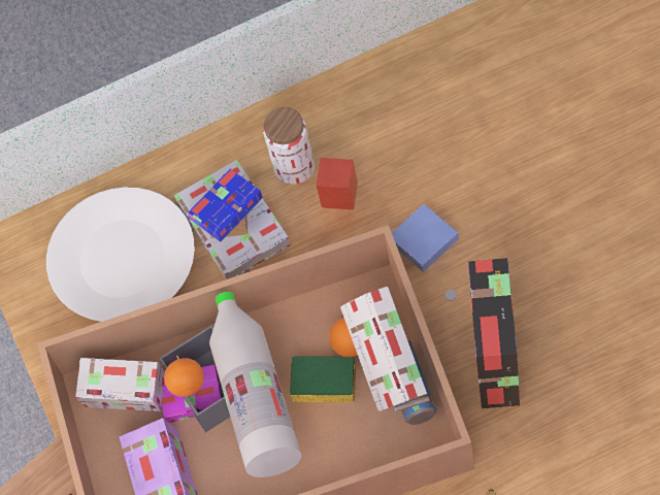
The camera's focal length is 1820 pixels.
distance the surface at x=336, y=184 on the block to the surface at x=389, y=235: 0.16 m.
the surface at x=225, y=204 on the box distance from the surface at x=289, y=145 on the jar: 0.15 m.
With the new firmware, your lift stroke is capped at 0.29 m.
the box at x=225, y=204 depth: 3.06 m.
